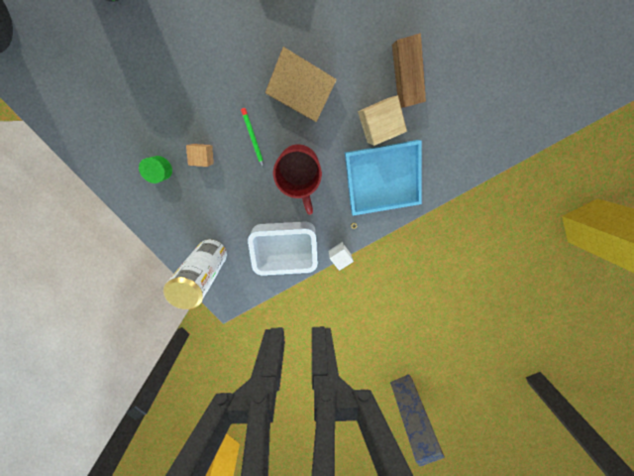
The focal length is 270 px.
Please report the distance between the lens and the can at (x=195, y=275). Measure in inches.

14.8

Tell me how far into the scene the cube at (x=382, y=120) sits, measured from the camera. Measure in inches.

14.4

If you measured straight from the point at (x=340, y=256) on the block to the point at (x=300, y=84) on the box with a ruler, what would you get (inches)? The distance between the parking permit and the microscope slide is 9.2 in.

10.6

